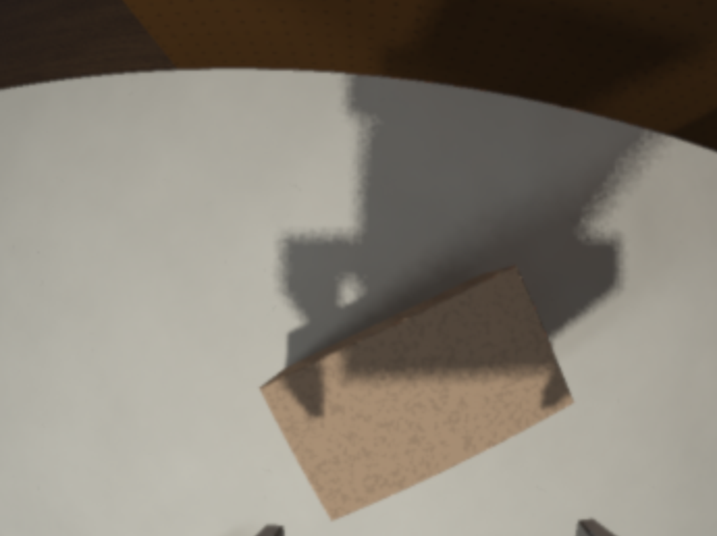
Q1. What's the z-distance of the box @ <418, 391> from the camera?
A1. 18.6 cm

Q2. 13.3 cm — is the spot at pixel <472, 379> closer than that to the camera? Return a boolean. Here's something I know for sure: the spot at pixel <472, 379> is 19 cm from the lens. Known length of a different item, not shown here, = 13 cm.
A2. False

